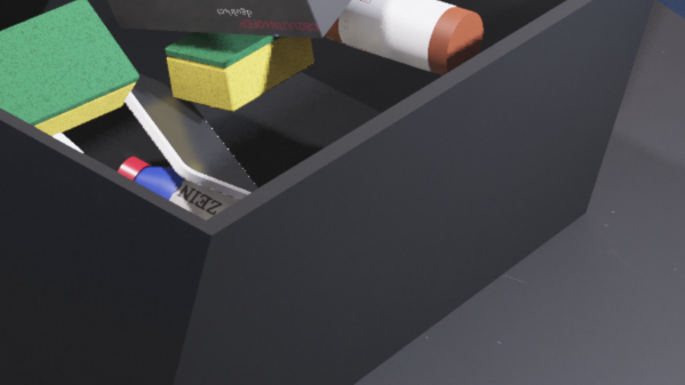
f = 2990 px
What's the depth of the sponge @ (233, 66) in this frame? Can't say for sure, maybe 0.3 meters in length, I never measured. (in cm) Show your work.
True span ~ 8.7 cm
Edge pixels: (169, 69), (292, 75)
Span in the image = sqrt((292 - 169)**2 + (75 - 69)**2) = 123 px
Depth = focal length * true span / span in the image = 2990 * 8.7 / 123 = 211.5 cm
